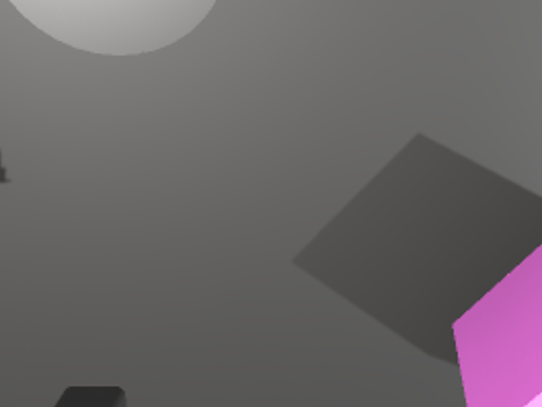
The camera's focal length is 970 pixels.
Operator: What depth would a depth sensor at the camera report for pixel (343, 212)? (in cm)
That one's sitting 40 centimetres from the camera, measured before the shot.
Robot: 40
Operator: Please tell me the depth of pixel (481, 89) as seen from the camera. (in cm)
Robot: 36.8
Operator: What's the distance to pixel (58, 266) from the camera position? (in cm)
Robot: 42
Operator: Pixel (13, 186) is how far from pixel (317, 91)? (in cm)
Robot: 12.7
